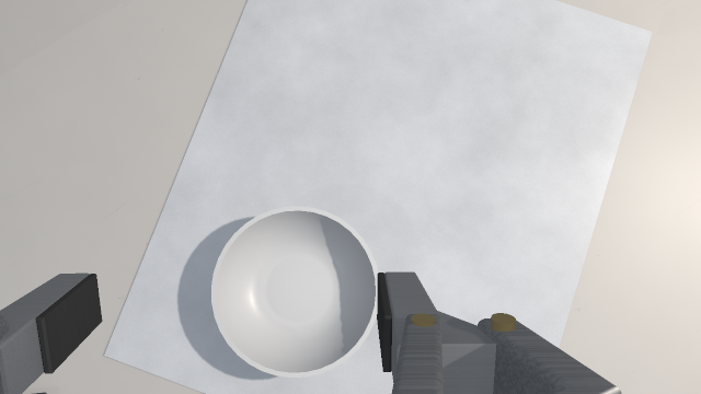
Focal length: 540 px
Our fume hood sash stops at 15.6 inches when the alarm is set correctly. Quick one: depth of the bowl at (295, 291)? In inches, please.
~14.4 inches
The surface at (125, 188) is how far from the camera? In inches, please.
~15 inches
